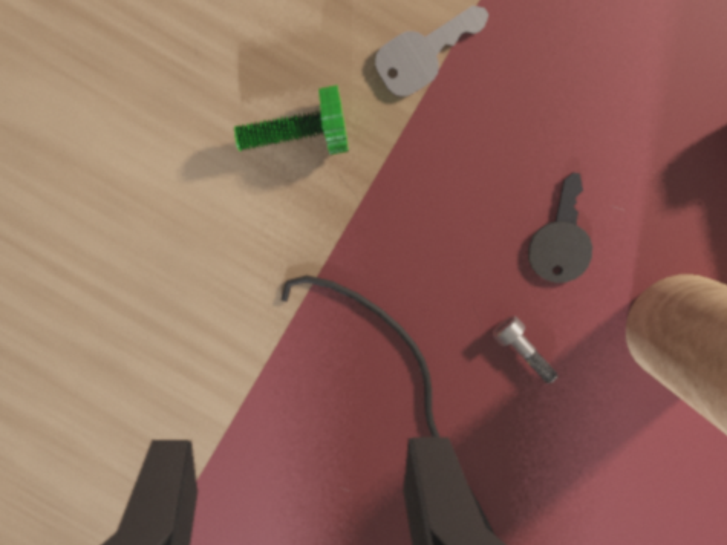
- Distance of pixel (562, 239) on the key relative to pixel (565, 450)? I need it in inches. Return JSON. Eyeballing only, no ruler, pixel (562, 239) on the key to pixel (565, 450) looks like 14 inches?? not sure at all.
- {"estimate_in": 3.3}
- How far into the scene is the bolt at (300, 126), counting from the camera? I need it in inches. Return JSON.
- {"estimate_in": 10}
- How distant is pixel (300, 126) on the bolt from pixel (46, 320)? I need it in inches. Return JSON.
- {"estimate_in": 5.1}
